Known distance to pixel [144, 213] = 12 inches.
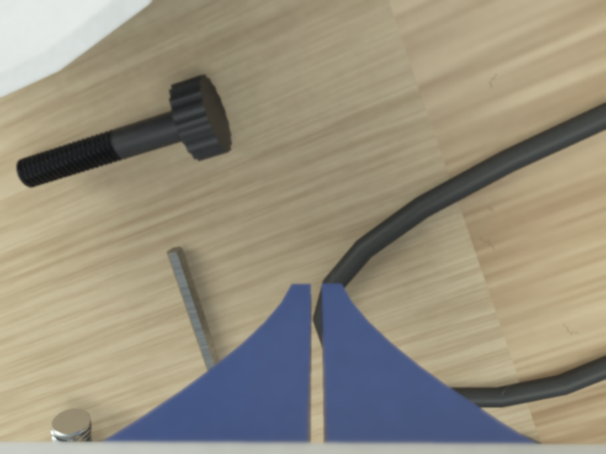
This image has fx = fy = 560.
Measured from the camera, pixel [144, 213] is 12 inches away.
